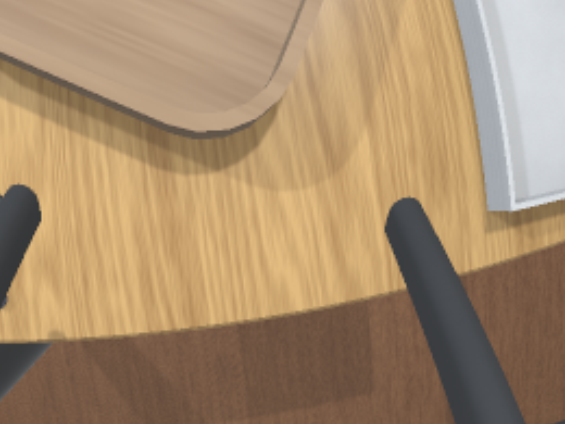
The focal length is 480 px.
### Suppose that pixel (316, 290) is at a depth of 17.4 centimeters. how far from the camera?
17.4 centimeters

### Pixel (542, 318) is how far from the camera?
102.8 centimeters

